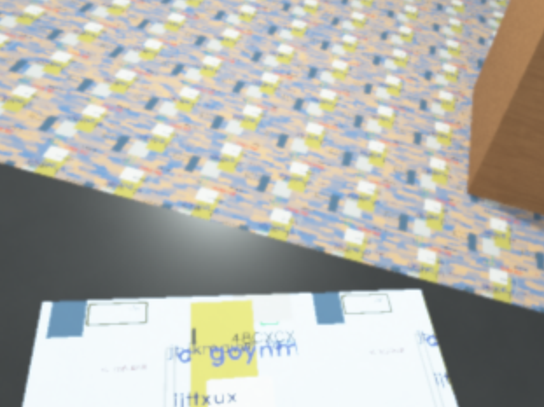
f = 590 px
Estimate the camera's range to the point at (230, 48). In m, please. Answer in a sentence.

It's 2.092 metres away.

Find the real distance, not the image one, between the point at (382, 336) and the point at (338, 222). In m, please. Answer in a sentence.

It comes to 1.24 metres.

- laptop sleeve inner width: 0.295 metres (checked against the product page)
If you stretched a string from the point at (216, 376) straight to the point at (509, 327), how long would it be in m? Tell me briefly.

Approximately 0.177 metres.

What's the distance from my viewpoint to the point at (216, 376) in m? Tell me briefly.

Looks like 0.307 metres.

